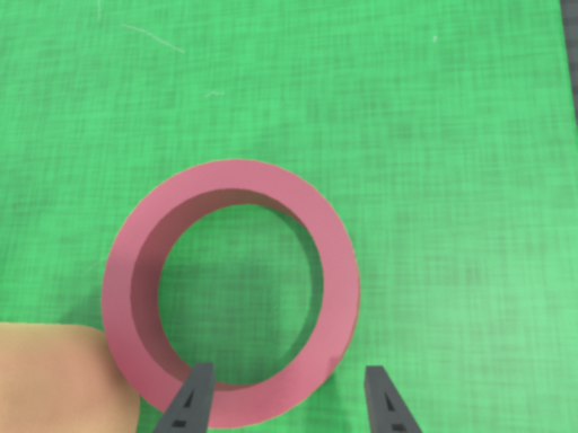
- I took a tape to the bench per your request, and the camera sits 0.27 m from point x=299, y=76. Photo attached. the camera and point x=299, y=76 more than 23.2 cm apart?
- Yes
